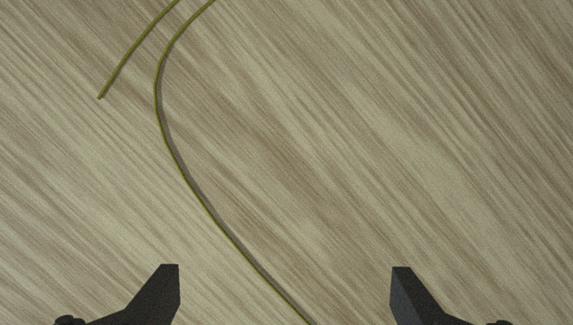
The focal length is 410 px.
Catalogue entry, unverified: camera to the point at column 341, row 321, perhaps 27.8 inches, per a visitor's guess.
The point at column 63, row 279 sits 15.5 inches from the camera.
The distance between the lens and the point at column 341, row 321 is 16.2 inches.
